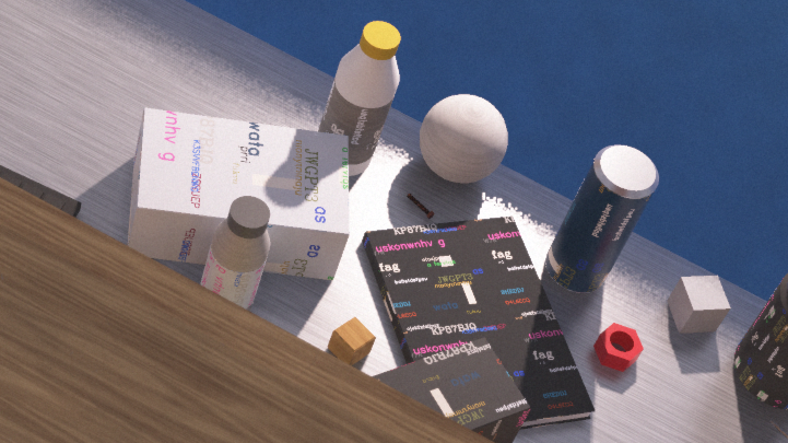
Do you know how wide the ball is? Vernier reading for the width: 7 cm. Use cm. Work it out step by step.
Actual span = 7.0 cm (given)
Answer: 7.0 cm
